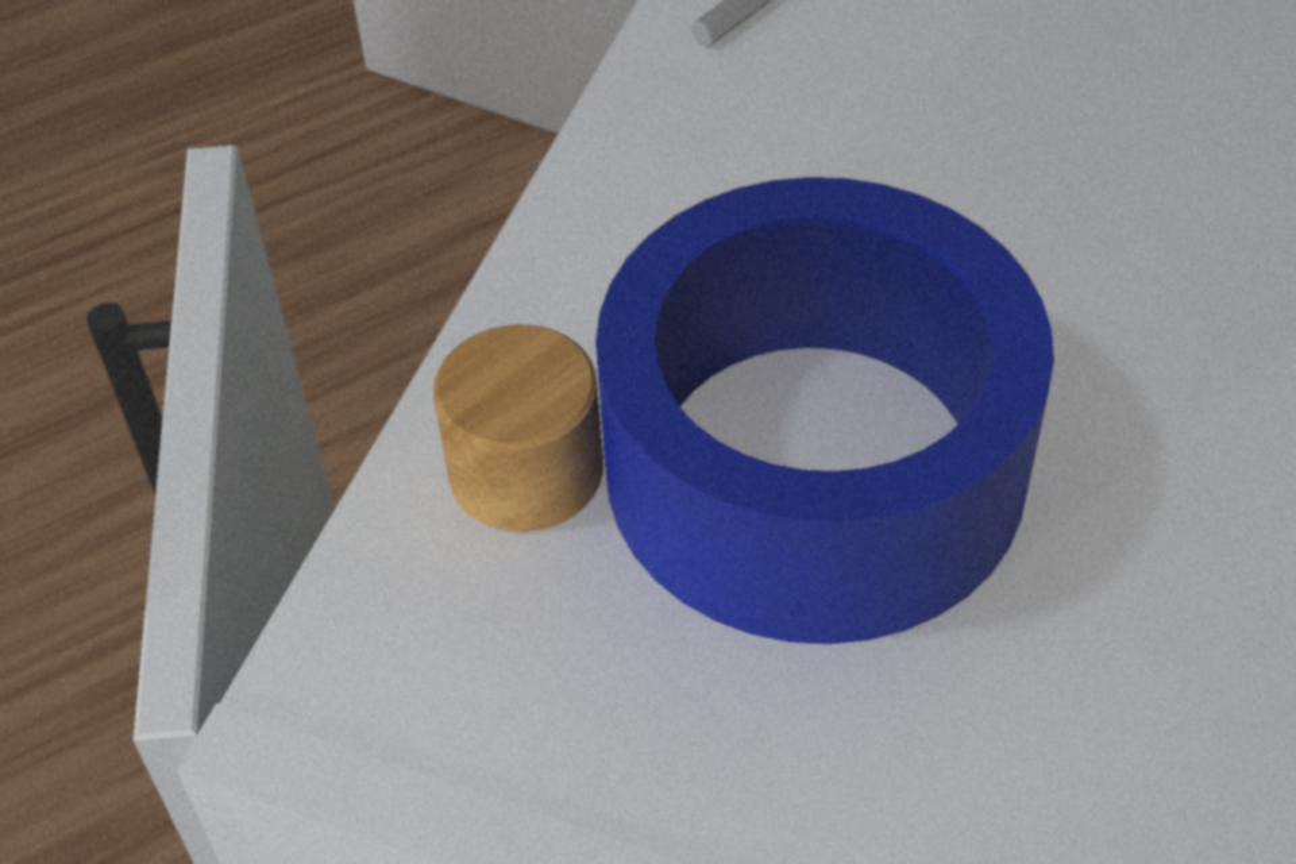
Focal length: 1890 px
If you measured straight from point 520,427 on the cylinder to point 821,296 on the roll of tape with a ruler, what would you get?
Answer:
89 millimeters
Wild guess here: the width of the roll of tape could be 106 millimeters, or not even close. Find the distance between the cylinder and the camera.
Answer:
430 millimeters
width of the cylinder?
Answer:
36 millimeters
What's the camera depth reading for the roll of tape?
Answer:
471 millimeters
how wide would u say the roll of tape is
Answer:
98 millimeters
